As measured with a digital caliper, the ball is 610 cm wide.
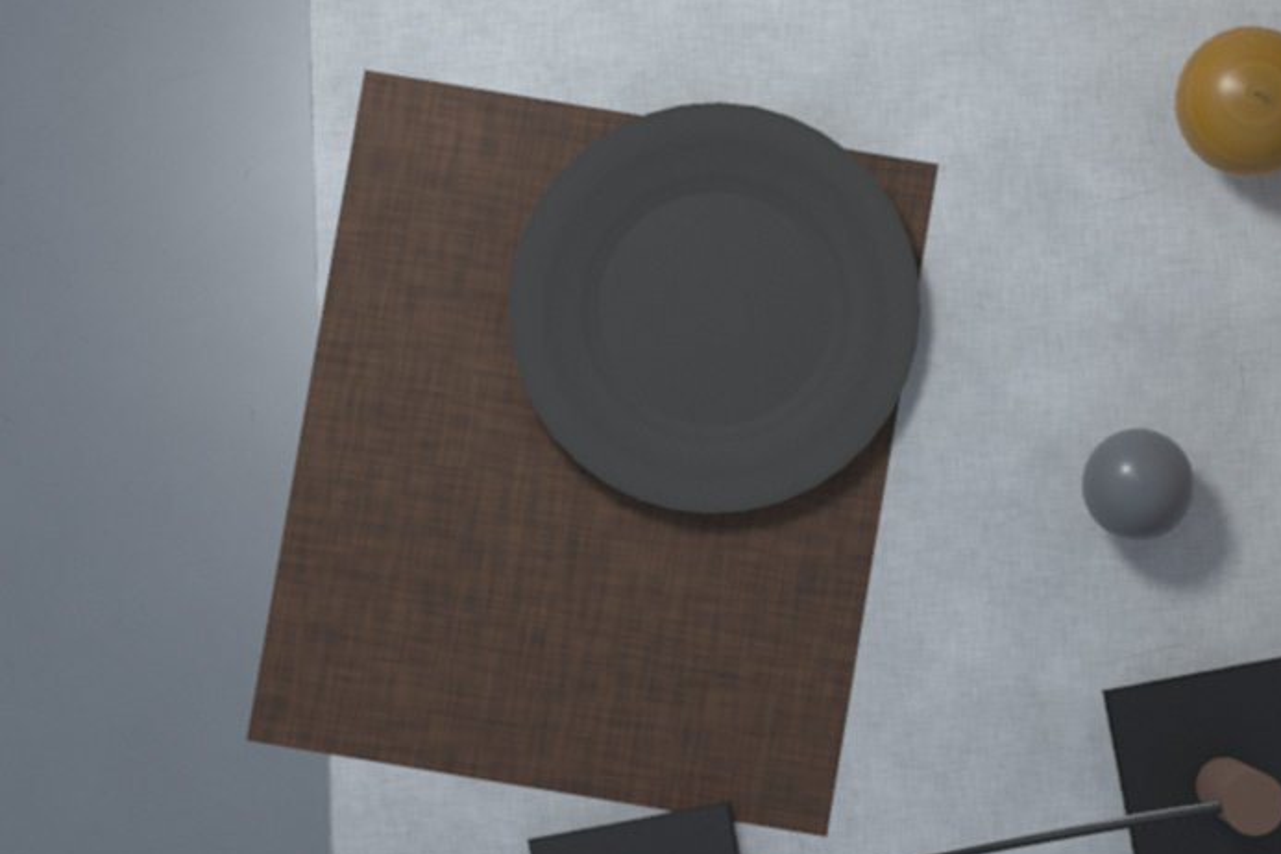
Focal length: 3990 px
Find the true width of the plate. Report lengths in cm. 21 cm
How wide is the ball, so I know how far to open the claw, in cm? About 6 cm, going by the photo. Is 610 cm a typo?
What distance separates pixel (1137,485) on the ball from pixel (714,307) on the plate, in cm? 25 cm
